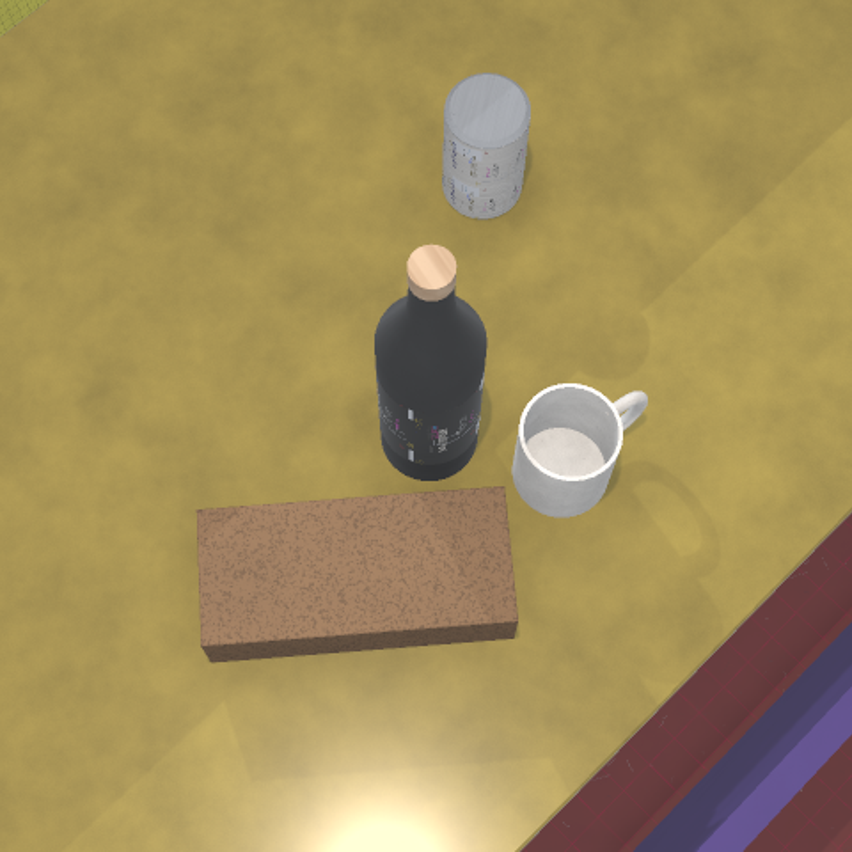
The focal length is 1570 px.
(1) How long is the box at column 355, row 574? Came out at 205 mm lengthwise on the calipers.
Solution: 205 mm
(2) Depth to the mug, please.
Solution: 1116 mm
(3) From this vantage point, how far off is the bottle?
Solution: 938 mm
